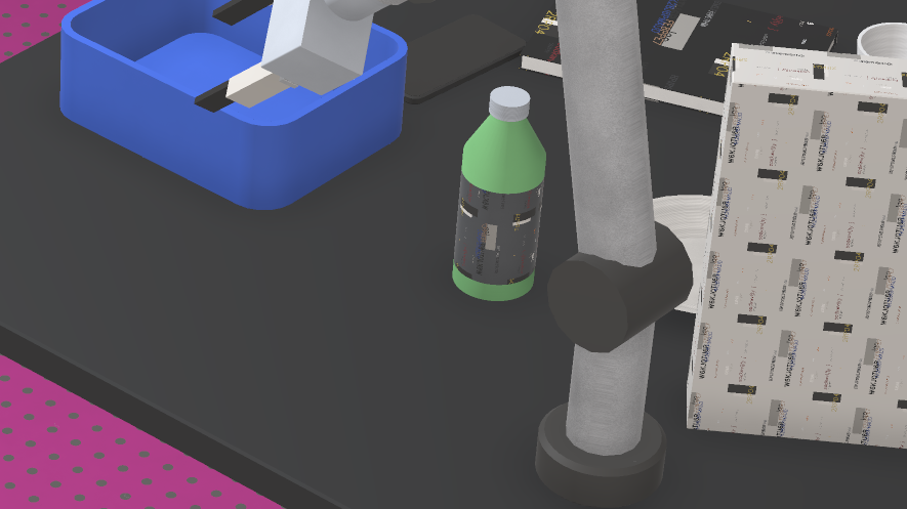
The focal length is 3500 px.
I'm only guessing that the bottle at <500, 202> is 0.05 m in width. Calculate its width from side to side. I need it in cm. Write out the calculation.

Depth ≈ 264.5 cm
Edges: (460, 189), (541, 197)
Span in the image = √((541 - 460)² + (197 - 189)²) = 81 px
Real span = depth · span in the image / focal length = 264.5 · 81 / 3500 = 6.1 cm
